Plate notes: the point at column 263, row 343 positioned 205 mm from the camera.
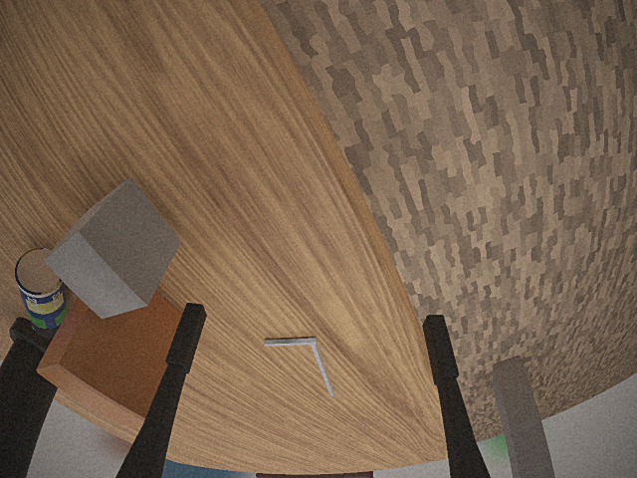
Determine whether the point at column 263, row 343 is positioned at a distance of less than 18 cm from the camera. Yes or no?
no

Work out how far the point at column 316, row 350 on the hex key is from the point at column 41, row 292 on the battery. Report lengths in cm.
19.3 cm

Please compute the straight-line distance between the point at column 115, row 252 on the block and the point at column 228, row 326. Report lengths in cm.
10.4 cm

